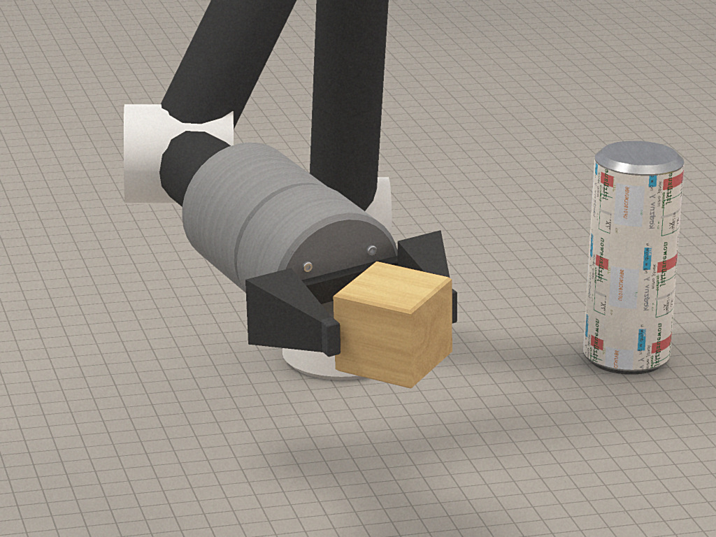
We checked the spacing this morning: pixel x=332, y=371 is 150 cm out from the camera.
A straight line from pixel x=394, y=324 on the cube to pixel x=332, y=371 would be 39.2 cm long.
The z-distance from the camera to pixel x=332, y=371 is 150 cm.
